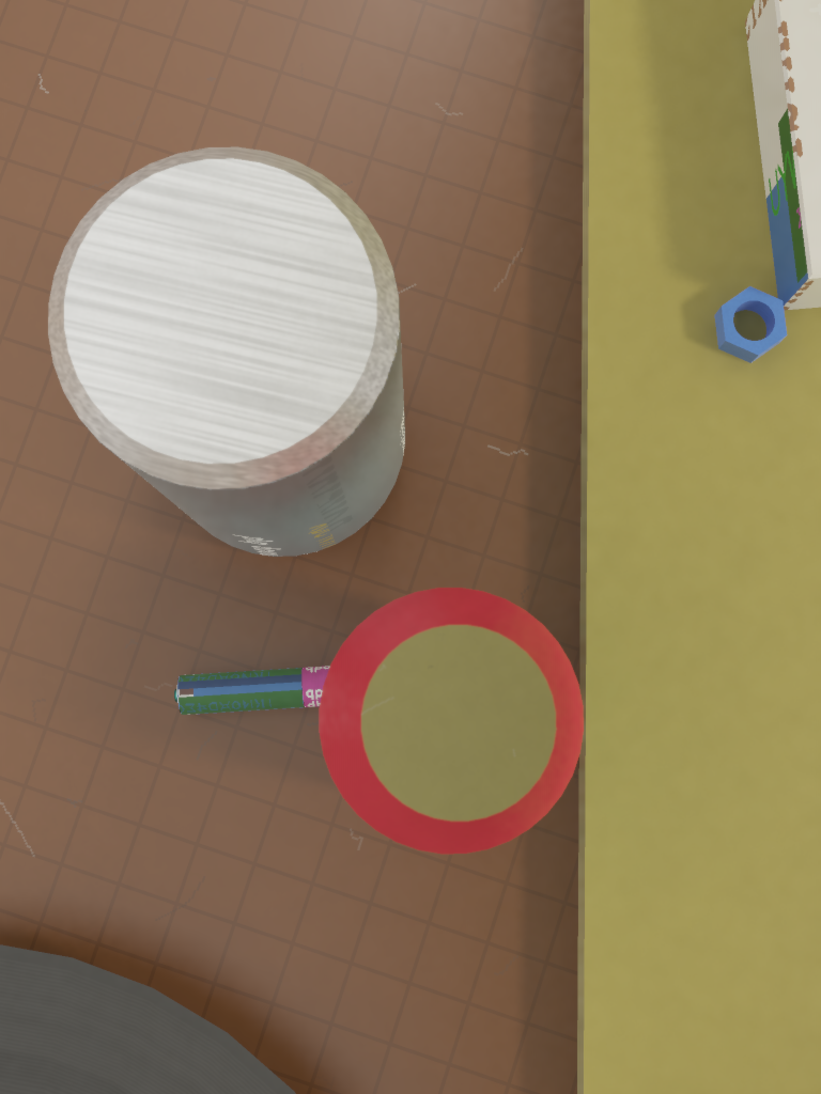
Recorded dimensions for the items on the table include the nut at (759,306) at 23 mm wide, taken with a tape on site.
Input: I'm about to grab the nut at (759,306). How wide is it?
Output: 23 mm
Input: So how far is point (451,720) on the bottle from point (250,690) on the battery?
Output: ~179 mm
